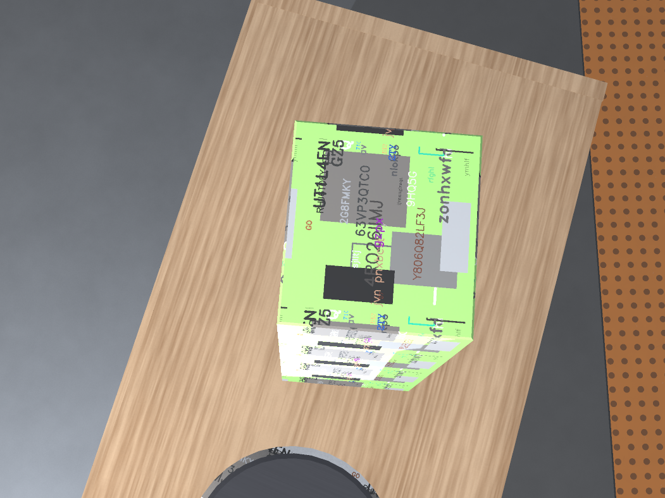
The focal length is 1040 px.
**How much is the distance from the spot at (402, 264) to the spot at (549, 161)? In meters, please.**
I get 0.246 m.

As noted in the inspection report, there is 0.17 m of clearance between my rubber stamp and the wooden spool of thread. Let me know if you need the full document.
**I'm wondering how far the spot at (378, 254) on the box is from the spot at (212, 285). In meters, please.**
approx 0.213 m

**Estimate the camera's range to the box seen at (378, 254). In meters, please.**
Roughly 0.353 m from the viewpoint.

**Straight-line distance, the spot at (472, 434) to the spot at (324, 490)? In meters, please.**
roughly 0.155 m

